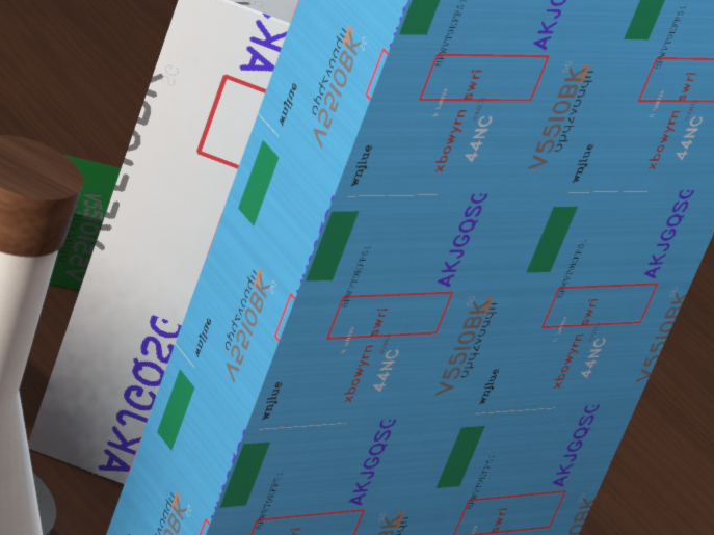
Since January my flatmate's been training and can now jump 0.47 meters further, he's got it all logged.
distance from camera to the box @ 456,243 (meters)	1.1
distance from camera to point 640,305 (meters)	1.17
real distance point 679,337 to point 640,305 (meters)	0.31
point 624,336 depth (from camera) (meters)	1.18
